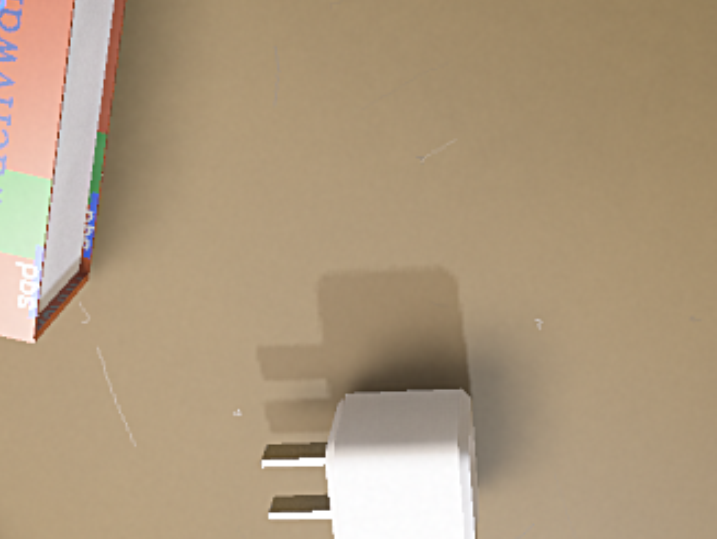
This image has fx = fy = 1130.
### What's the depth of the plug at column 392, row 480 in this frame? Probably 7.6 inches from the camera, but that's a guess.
8.8 inches

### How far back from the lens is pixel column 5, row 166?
8 inches

